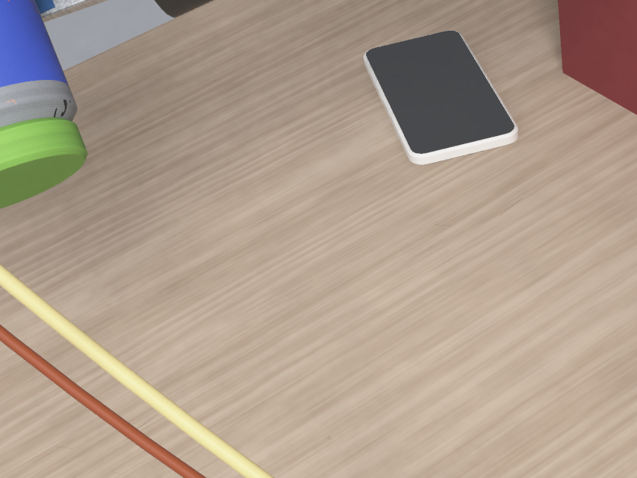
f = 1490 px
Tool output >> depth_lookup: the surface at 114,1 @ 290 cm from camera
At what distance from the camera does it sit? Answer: 290 cm.
